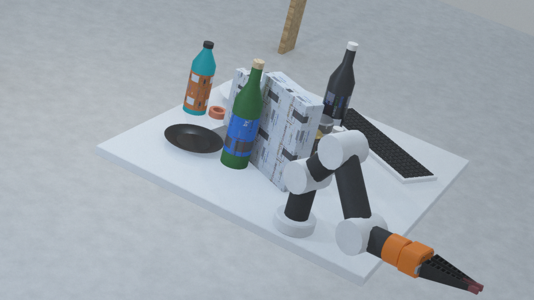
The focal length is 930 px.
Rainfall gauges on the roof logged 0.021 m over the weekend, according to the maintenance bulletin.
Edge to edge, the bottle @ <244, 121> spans 0.07 m.
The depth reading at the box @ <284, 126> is 2.39 m.
